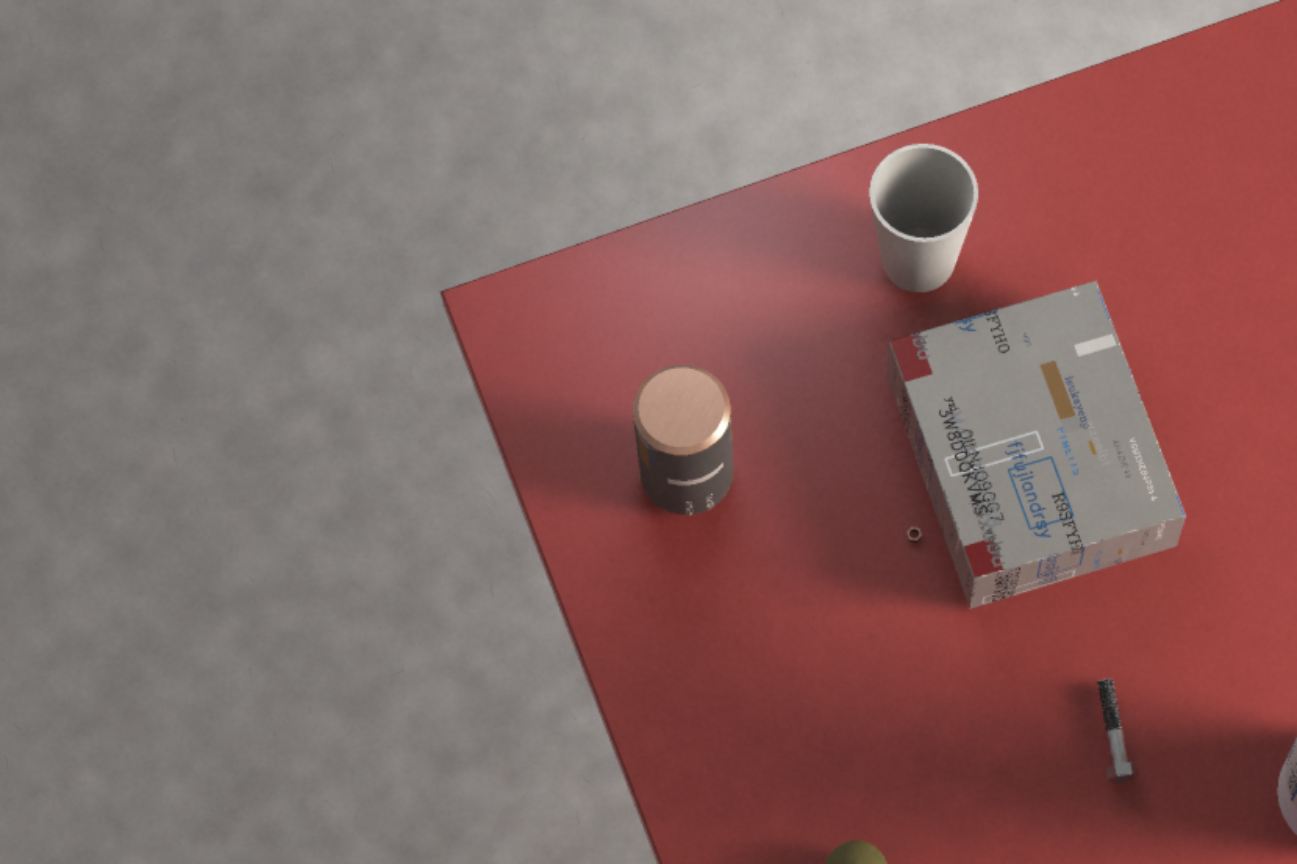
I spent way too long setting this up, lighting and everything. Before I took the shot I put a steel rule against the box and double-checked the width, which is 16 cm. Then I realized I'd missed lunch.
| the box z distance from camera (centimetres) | 233 |
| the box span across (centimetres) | 16 |
